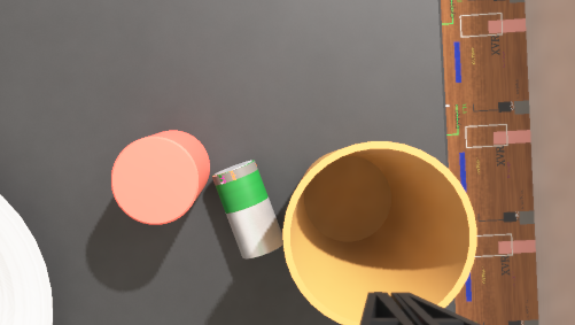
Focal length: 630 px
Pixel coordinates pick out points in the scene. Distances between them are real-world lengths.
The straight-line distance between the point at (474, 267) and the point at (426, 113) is 85.9 cm.
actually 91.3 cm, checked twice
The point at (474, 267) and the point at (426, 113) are 91.3 cm apart.
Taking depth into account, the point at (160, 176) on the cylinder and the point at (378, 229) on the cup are 14.5 cm apart.
